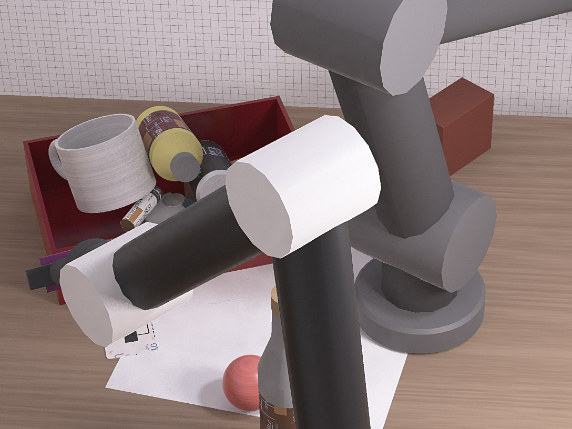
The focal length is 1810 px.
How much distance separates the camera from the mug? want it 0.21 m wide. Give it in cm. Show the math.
Actual span ≈ 9.5 cm
Endpoints: (63, 178), (145, 150)
Apparent span = √((145 - 63)² + (178 - 150)²) = 87 px
Depth = focal length · actual span / apparent span = 1810 · 9.5 / 87 = 197.6 cm
